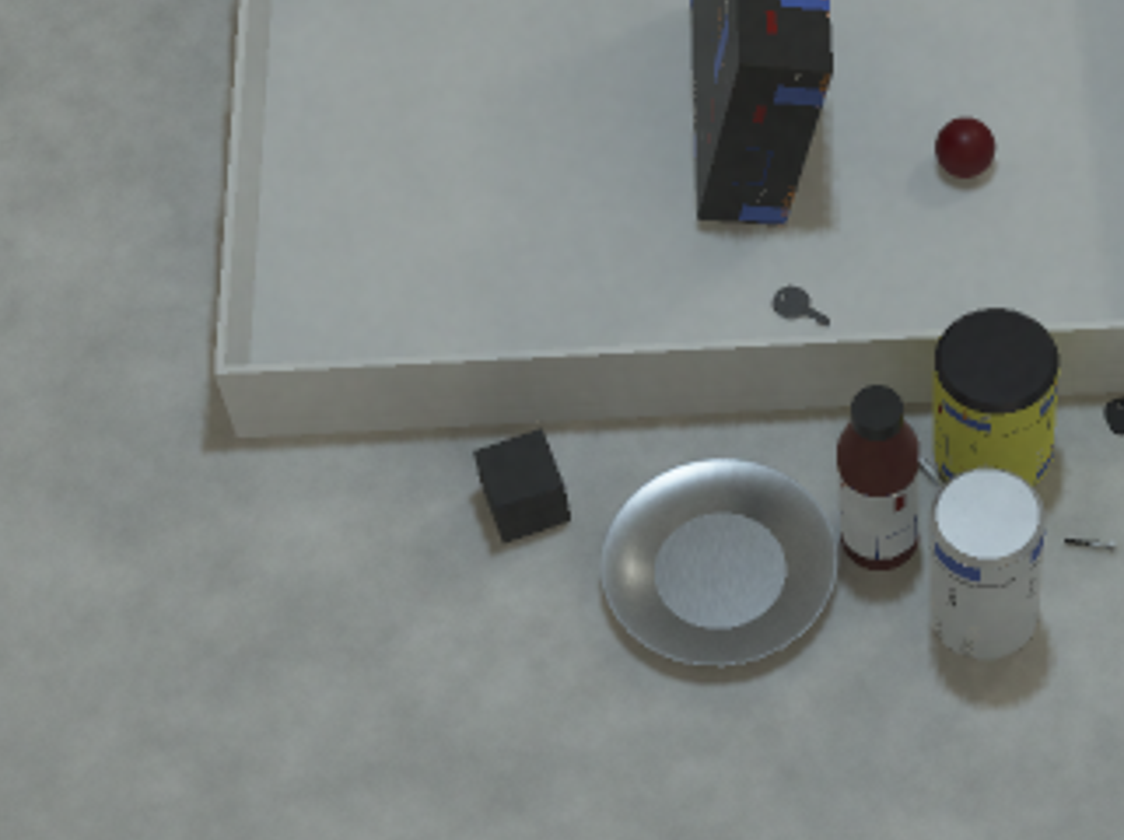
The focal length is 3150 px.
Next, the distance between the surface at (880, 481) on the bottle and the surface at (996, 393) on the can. 0.09 meters or so.
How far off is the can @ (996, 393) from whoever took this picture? It's roughly 1.85 meters from the lens.
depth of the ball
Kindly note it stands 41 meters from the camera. It looks closer to 2.03 meters, so I'd double-check that 41 meters.
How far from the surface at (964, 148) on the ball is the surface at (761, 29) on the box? It's about 0.18 meters.
